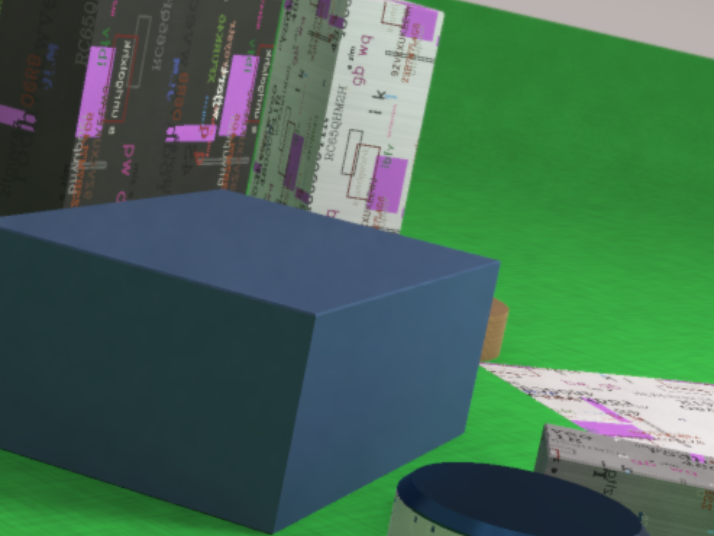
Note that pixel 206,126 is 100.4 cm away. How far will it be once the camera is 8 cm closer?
That would be 92.4 cm.
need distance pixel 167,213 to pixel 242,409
I get 14.8 cm.
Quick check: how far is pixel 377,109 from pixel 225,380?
It comes to 44.2 cm.
